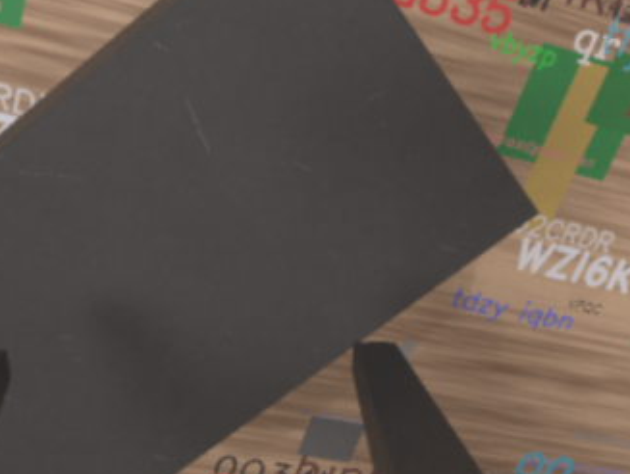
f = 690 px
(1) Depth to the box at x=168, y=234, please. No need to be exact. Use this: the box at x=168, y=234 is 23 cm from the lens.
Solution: 23 cm, going by the figure you gave.
